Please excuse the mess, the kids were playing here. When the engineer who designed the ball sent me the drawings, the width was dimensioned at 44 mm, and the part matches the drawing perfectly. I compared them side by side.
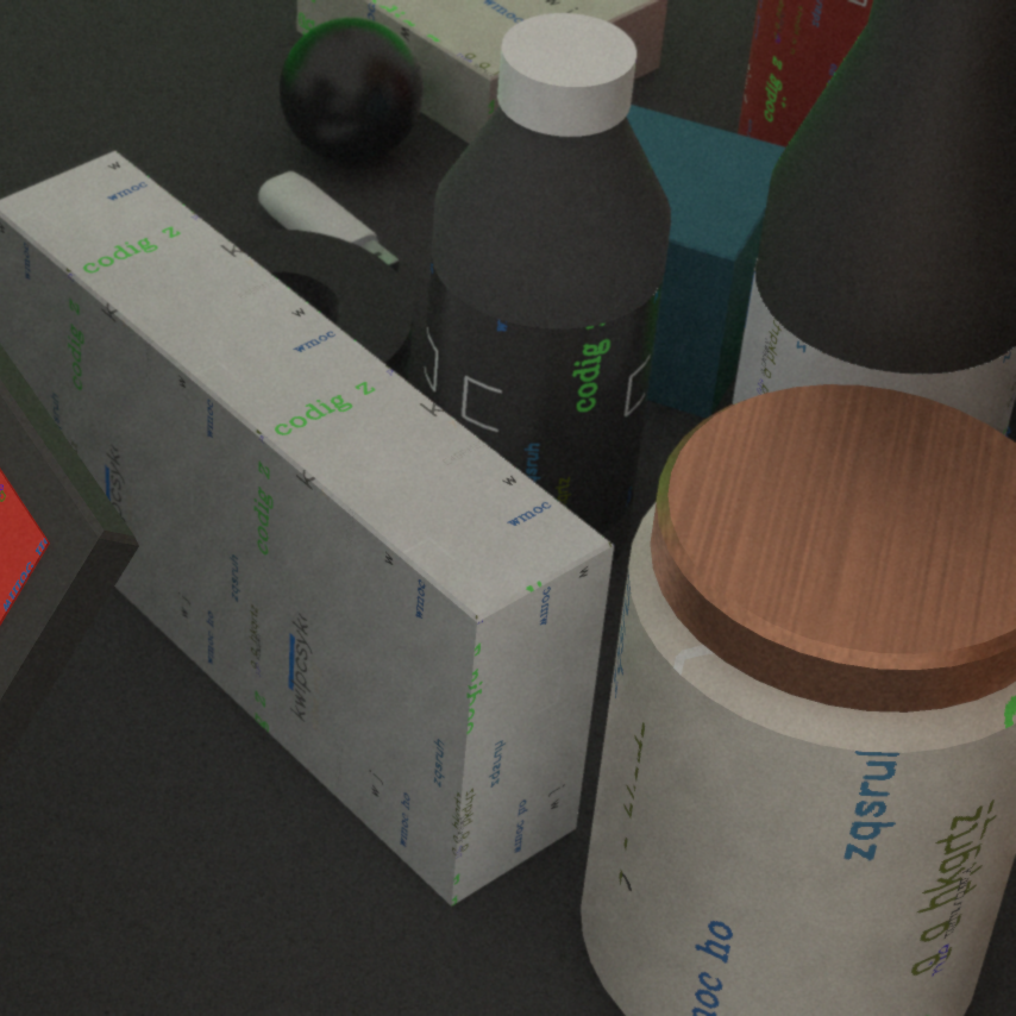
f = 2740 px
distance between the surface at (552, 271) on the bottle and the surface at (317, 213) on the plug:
187 mm
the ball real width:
44 mm
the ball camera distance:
836 mm
